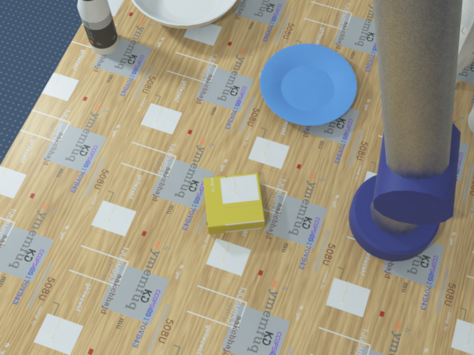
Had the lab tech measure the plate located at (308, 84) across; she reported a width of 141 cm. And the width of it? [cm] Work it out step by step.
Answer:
141 cm can't be right, so I'll go by the picture.
Distance from the camera: about 98.7 cm
Edges: (260, 84), (356, 84)
Span in pixels = 356 - 260 = 96 px
Focal length: about 680 px
Actual span = distance from the camera * span in pixels / focal length = 98.7 * 96 / 680 = 13.9 cm
